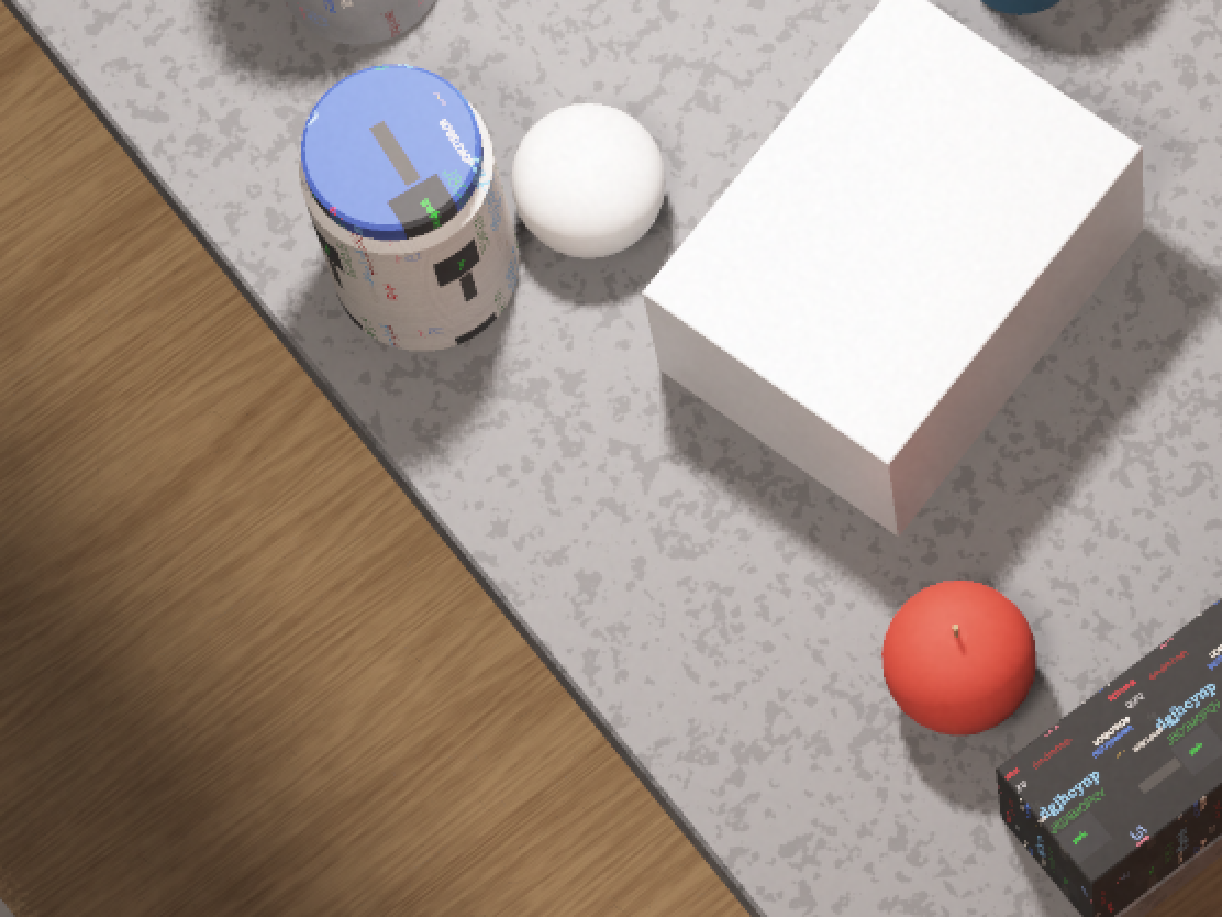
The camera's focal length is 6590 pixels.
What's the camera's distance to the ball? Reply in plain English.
Depth: 282 cm.
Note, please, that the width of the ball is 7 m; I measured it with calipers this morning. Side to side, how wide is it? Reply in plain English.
It looks closer to 7 cm, so I'd double-check that 7 m.
